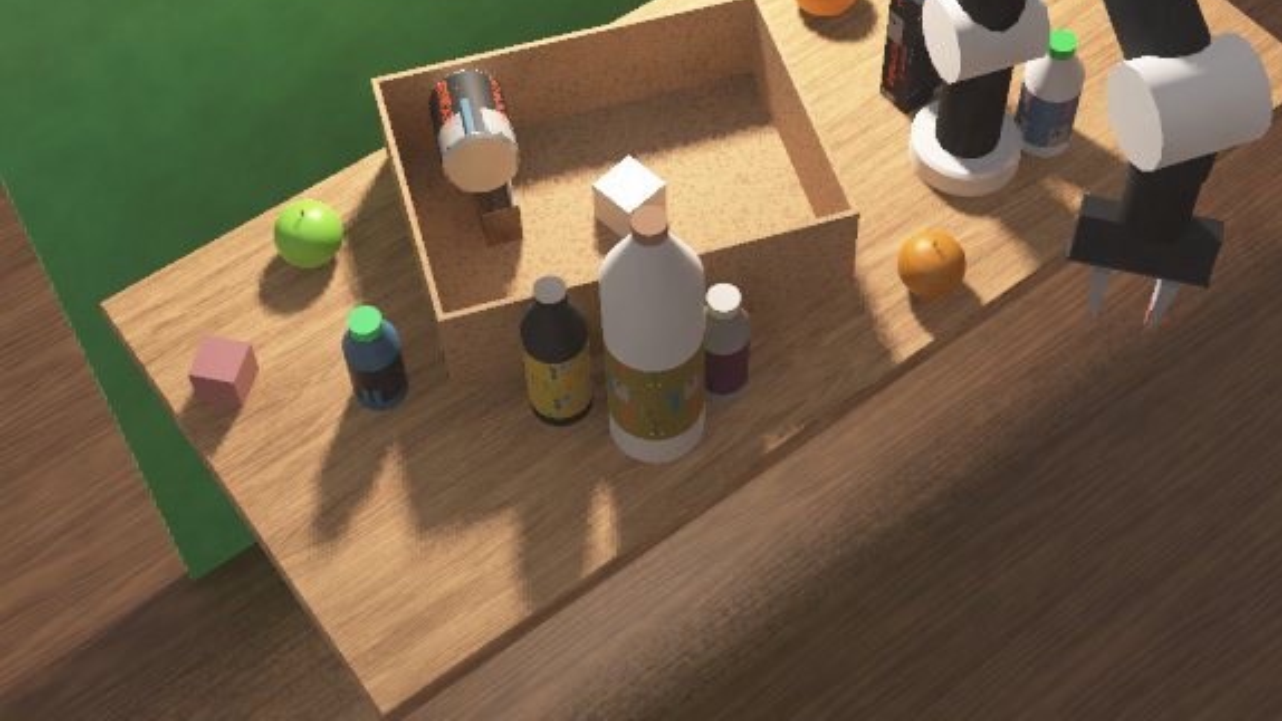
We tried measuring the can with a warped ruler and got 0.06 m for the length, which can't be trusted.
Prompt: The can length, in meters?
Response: 0.12 m

